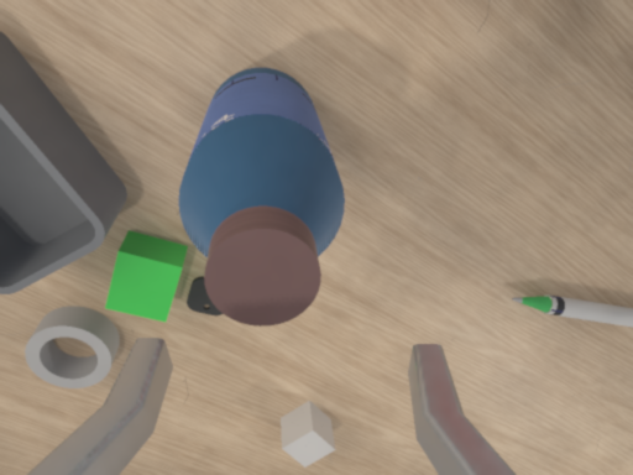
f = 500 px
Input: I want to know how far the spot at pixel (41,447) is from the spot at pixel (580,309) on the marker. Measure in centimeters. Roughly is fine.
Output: Estimated: 38 centimeters.
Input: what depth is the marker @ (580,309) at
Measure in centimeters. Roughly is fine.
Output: 32 centimeters, roughly.
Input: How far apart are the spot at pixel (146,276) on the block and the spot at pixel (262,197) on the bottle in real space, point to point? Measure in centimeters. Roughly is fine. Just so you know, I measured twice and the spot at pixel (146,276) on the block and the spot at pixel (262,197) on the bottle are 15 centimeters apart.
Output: No need to estimate: it's 15 centimeters.
